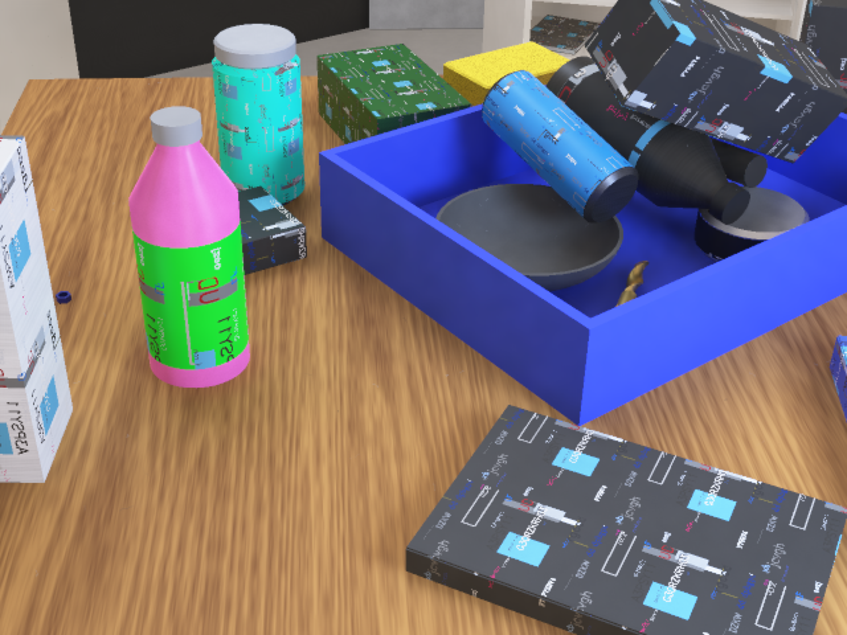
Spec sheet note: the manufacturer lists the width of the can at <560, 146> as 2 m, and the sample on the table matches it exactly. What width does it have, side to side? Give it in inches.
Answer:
That 2 m doesn't fit this picture. I'd estimate 2in.
